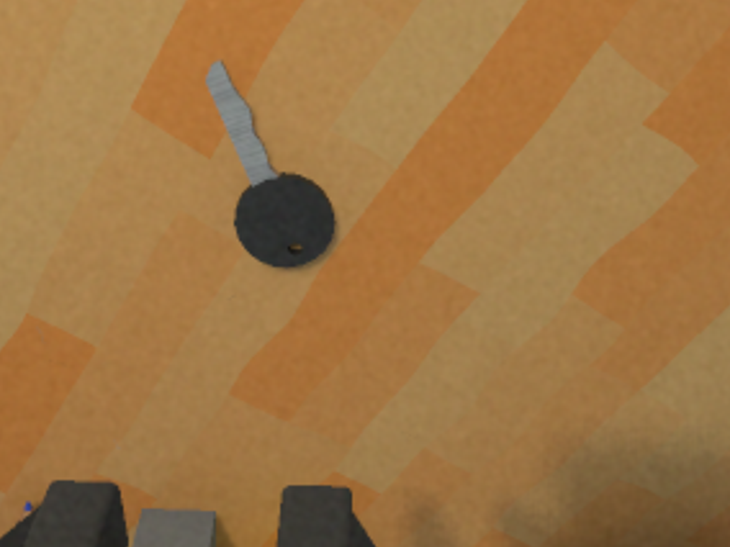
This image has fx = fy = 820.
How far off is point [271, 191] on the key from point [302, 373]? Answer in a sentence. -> Measured in 3D, the distance from point [271, 191] on the key to point [302, 373] is 0.065 m.
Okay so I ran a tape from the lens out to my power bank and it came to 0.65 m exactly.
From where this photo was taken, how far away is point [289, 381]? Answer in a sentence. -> The distance from the camera to point [289, 381] is 0.258 m.
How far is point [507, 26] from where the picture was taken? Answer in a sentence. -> The range from the camera to point [507, 26] is 0.205 m.
